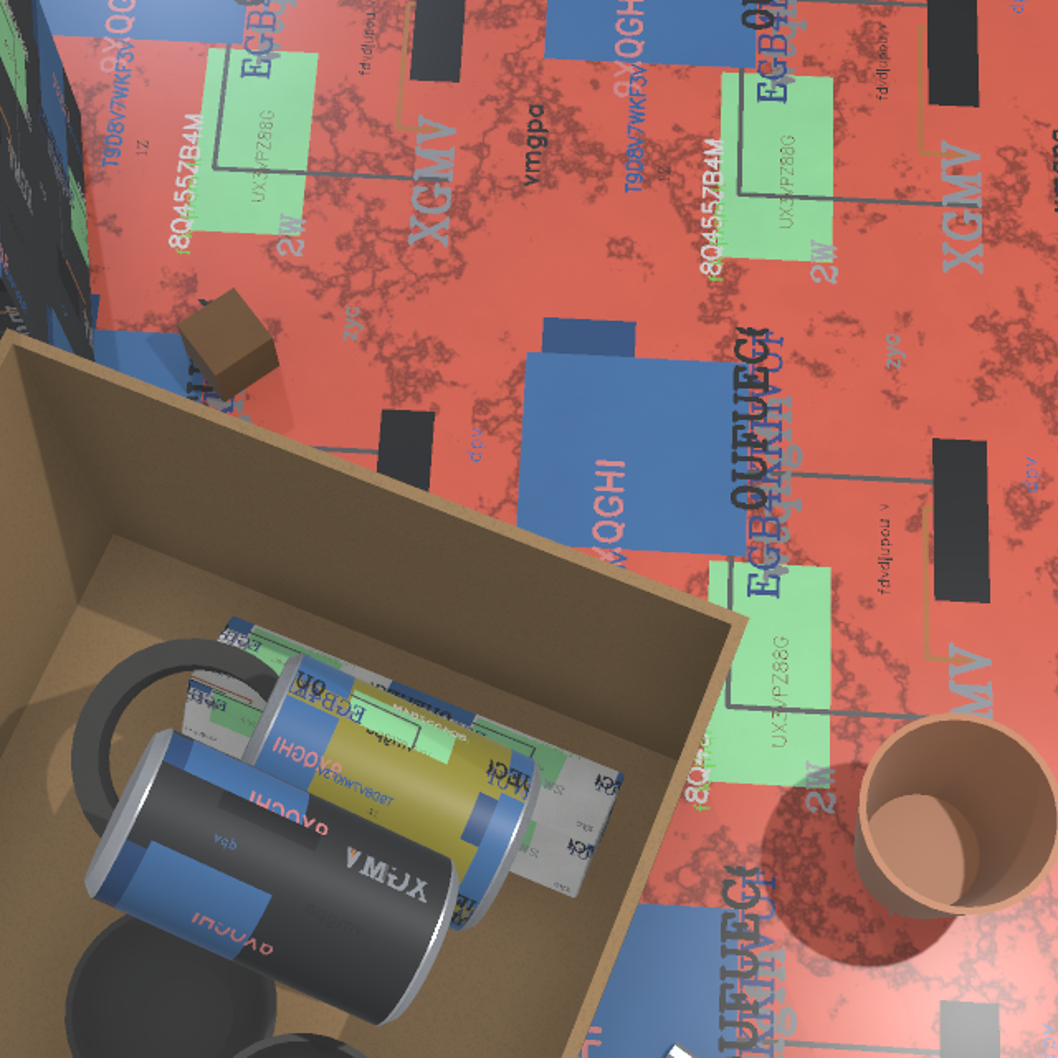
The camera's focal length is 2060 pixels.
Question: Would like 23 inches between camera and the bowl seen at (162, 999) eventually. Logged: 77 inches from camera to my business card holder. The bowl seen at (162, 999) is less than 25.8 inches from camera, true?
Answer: No.

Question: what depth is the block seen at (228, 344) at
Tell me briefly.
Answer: Its depth is about 38.8 inches.

